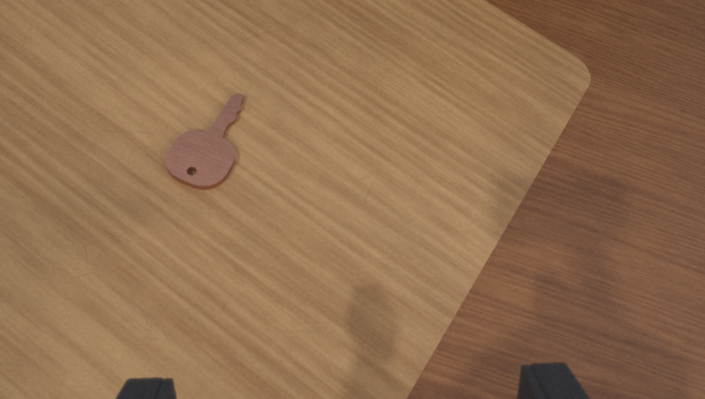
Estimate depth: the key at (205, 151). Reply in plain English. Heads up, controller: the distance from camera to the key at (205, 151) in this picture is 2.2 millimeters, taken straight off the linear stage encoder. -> I think there's been a mix-up: it looks like 222 millimeters, not 2.2 millimeters.
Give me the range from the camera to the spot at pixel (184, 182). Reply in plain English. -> I'd estimate 215 millimeters.
